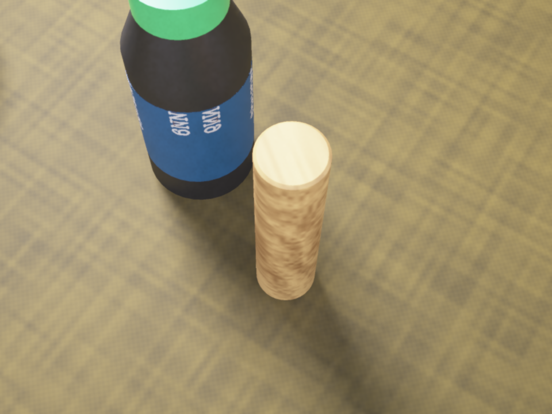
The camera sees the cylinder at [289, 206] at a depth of 22 centimeters.
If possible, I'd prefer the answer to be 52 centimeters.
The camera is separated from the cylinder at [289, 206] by 22 centimeters.
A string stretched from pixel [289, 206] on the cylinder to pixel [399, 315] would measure 9 centimeters.
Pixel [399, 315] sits 28 centimeters from the camera.
